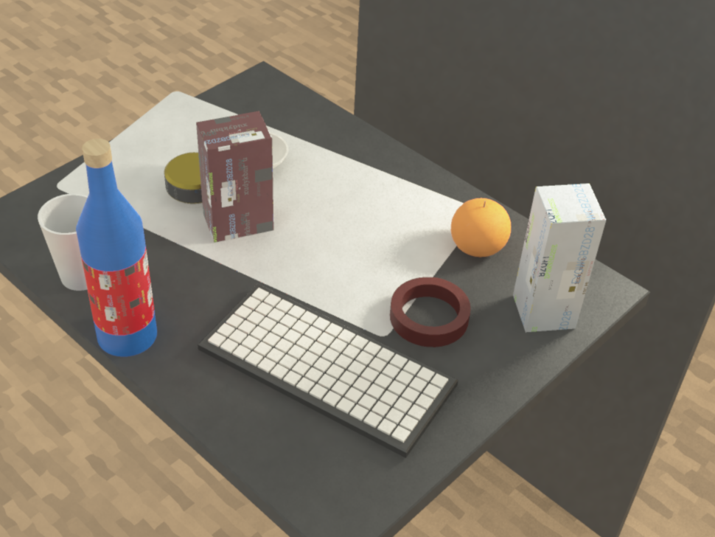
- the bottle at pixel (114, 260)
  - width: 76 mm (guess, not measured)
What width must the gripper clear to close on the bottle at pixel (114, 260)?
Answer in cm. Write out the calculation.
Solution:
Depth ~ 120.3 cm
Edges: (80, 253), (144, 241)
Size in the image = sqrt((144 - 80)**2 + (253 - 241)**2) = 65 px
Focal length ~ 1040 px
True size = depth * size in the image / focal length = 120.3 * 65 / 1040 = 7.5 cm
